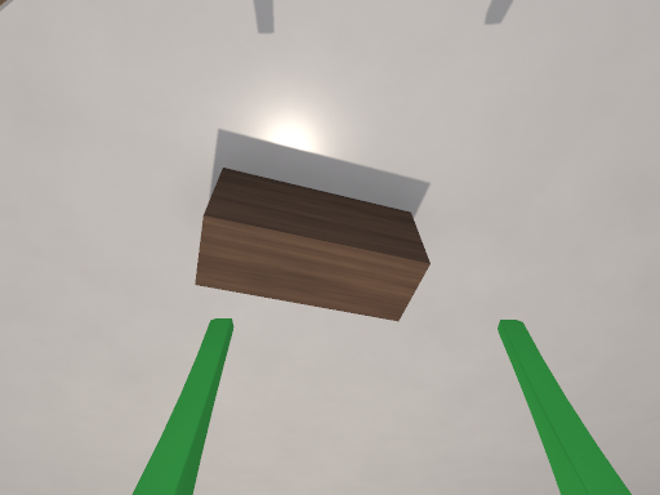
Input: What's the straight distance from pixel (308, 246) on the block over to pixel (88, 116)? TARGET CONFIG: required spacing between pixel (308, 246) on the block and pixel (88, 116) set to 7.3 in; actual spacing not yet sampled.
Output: 5.8 in
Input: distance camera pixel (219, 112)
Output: 9 in
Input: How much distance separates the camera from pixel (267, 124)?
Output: 9.2 in
